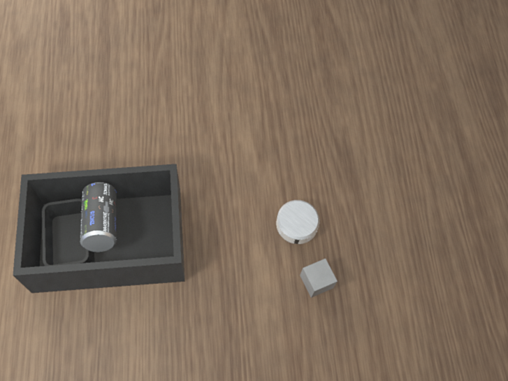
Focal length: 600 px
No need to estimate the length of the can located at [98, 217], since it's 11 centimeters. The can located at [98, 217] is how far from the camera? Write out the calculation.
Physical span = 11.0 cm, as given
Endpoints: (98, 182), (98, 251)
Span in pixels = 251 − 182 = 69 px
Distance = focal length × physical span / span in pixels = 600 × 11.0 / 69 = 95.7 cm
